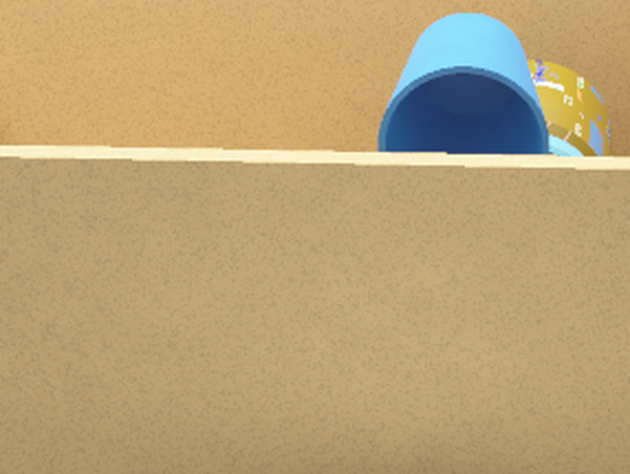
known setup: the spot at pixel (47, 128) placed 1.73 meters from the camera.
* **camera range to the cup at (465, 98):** 1.61 meters
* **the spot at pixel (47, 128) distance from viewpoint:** 1.73 meters
